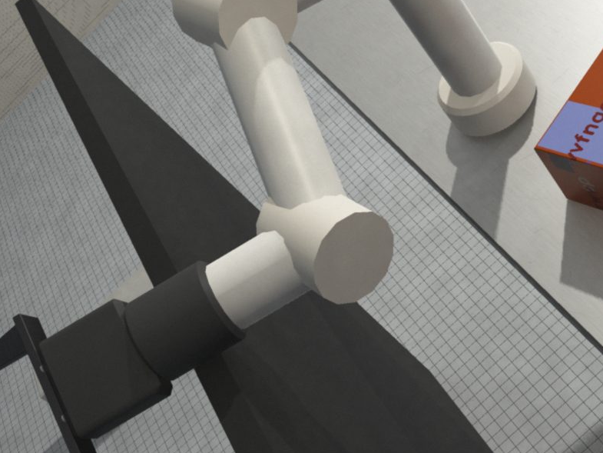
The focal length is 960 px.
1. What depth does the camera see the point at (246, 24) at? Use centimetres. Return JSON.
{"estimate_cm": 60.2}
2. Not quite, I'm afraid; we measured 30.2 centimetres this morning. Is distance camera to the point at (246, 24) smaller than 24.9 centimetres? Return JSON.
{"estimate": false}
